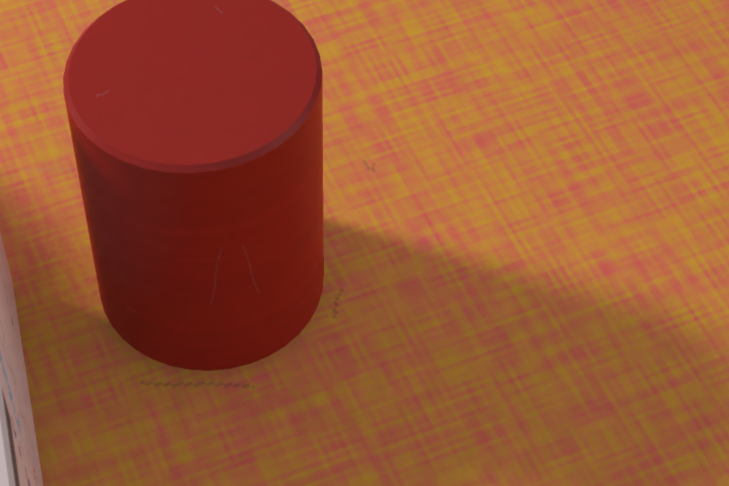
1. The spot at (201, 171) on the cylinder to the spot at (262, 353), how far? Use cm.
~5.8 cm
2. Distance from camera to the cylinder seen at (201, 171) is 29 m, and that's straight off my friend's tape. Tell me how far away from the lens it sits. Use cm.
About 29.4 cm, going by the photo. Is 29 m a typo?
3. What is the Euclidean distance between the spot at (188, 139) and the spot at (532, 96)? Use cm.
Estimated: 11.3 cm.
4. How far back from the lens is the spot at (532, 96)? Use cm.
Close to 38.8 cm.
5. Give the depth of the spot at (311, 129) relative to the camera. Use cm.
30.7 cm from the camera.
